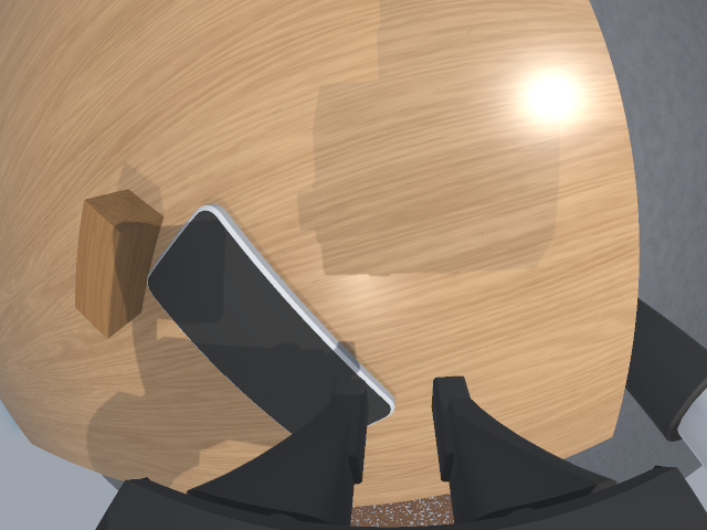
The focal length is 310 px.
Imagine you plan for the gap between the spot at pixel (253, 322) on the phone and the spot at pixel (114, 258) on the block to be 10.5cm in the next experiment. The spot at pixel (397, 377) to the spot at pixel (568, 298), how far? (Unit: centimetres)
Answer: roughly 9.9cm
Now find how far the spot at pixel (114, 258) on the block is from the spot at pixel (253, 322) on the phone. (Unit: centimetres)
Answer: roughly 7.6cm
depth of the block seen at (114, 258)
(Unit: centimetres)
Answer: roughly 11.5cm
